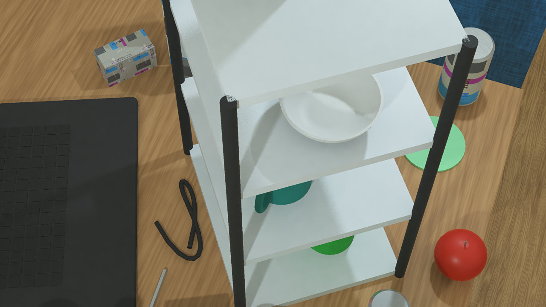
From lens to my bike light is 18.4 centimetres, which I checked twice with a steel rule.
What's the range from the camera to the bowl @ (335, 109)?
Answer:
102.6 centimetres
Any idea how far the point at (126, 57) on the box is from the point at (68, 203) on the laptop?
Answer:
24.6 centimetres
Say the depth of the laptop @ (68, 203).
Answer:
135.9 centimetres
